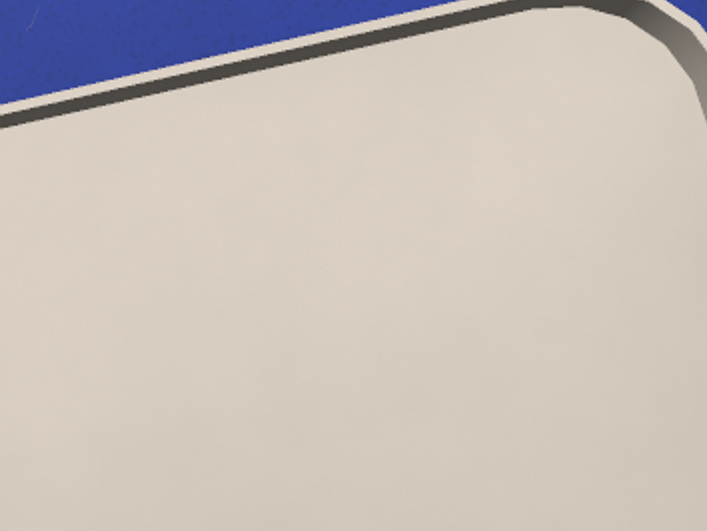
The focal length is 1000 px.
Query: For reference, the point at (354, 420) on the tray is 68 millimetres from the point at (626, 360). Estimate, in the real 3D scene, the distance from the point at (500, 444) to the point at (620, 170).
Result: 72 millimetres
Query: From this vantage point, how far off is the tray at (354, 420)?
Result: 247 millimetres
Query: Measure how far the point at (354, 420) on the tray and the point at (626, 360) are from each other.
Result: 68 millimetres
